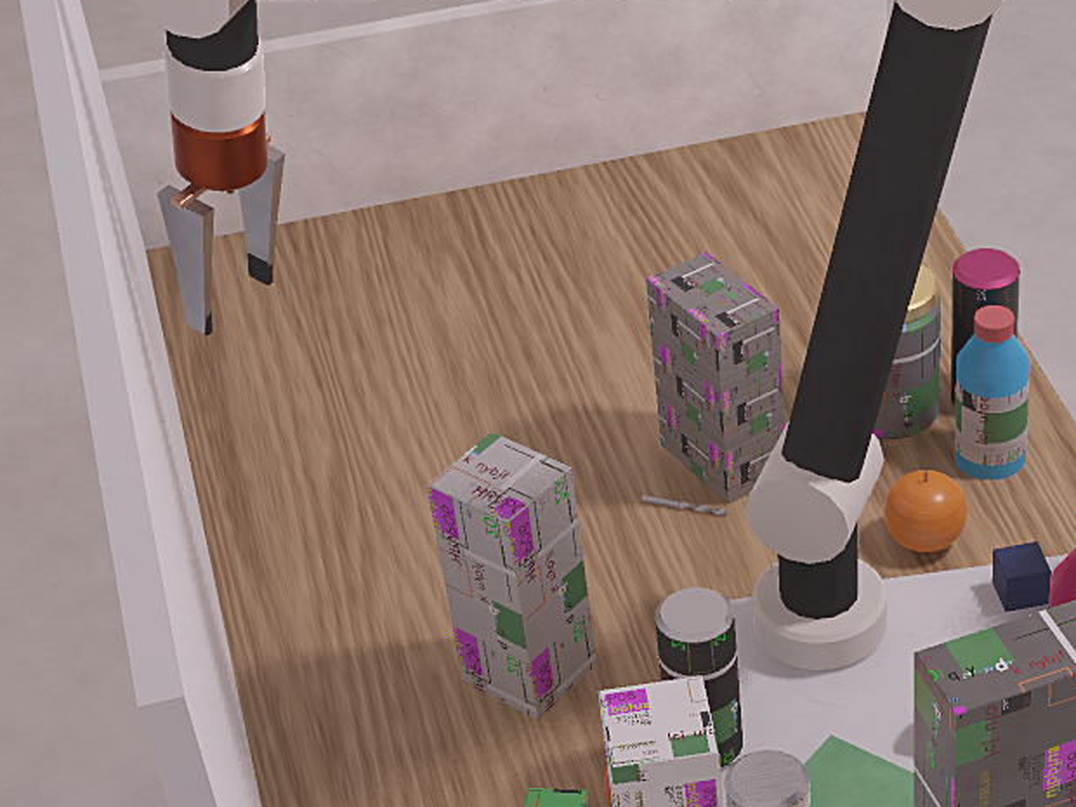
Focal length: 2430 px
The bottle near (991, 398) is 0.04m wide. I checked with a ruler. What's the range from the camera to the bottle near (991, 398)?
1.36m
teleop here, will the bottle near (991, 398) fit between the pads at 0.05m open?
yes
